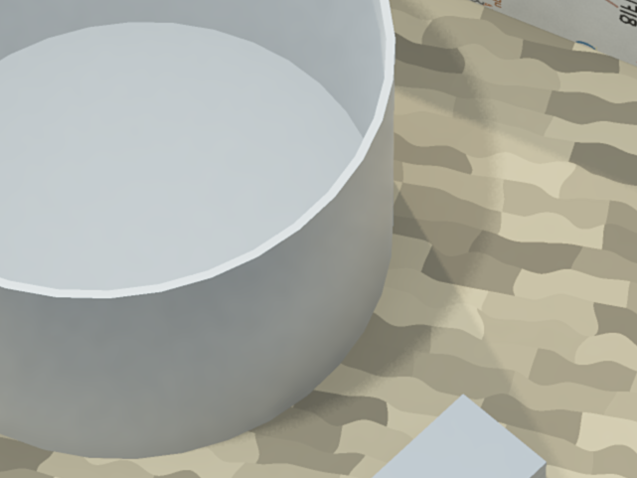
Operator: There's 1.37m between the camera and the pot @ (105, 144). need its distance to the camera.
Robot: 1.37m.
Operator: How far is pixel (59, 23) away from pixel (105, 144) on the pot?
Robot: 0.06m.
